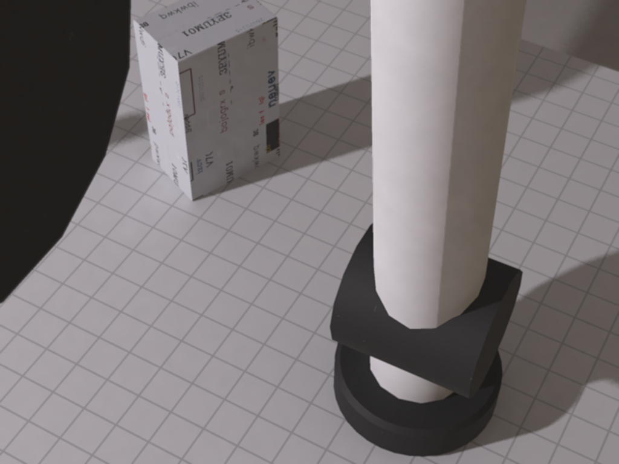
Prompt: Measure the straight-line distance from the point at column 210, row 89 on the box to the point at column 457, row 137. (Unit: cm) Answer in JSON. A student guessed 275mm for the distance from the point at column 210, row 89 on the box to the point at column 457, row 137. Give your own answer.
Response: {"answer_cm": 37.2}

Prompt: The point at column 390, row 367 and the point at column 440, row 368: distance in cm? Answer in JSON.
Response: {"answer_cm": 5.8}

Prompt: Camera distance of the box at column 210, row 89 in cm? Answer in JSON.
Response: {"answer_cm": 87.4}

